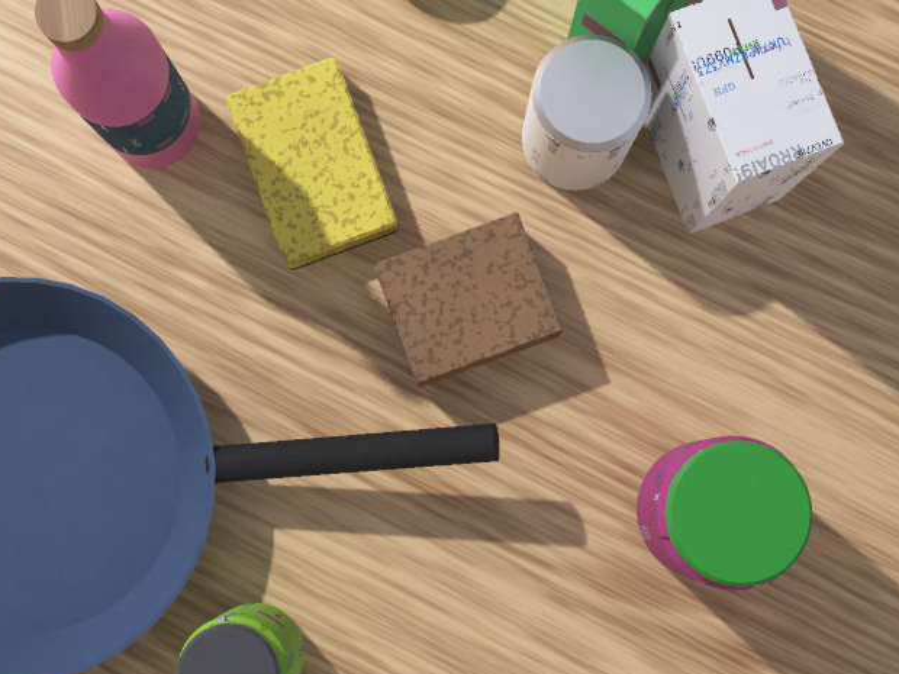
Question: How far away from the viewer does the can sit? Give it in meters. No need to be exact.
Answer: 0.87 m

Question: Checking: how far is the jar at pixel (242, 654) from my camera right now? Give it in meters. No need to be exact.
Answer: 0.84 m

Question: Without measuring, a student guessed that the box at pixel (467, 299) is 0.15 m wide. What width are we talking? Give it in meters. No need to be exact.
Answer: 0.09 m

